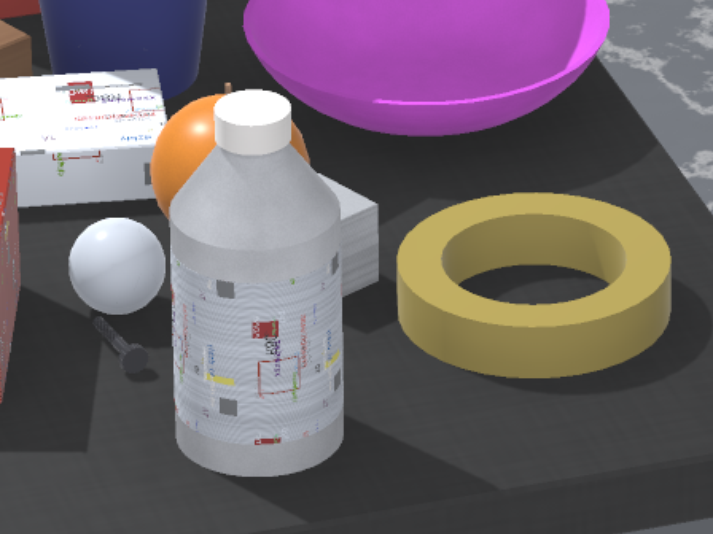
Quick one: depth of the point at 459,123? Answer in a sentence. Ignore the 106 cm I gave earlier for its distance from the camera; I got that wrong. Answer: Measured from the camera, the point at 459,123 is 323 cm away.
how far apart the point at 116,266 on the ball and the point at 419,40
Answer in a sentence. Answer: The point at 116,266 on the ball and the point at 419,40 are 27 cm apart.
